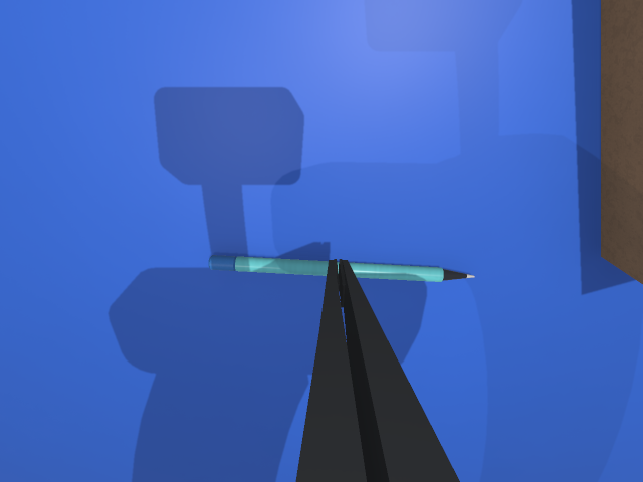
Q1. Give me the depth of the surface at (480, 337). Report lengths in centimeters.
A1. Around 20 centimeters.

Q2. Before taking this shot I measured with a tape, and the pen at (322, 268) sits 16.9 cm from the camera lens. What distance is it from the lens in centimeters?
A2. 16.9 centimeters.

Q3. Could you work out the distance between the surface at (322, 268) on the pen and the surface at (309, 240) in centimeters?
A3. Around 1.6 centimeters.

